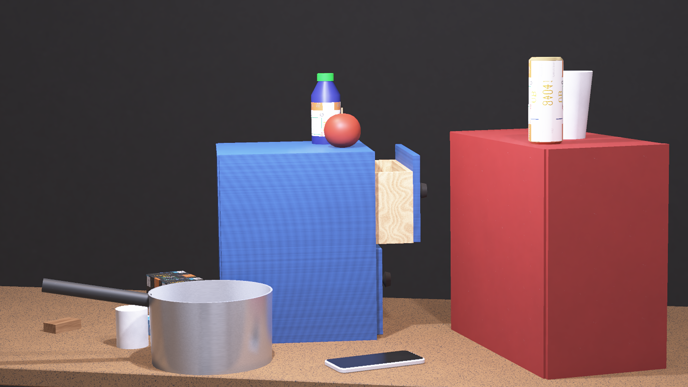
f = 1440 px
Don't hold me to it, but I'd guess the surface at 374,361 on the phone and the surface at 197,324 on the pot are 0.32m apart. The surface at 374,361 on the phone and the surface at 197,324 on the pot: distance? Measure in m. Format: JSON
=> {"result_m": 0.29}
